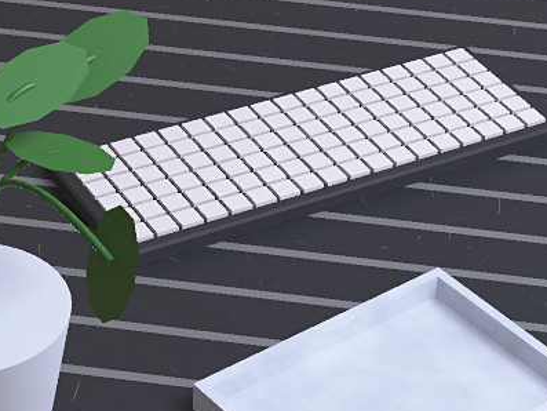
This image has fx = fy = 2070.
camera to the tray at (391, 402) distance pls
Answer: Roughly 128.1 centimetres.
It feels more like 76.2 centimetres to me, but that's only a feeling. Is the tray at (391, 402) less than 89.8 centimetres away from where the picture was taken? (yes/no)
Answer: No
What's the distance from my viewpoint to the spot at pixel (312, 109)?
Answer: Around 152.3 centimetres.
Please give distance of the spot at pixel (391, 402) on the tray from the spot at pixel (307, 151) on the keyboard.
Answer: About 25.9 centimetres.
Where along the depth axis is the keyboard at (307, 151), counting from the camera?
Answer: 147.8 centimetres, roughly.
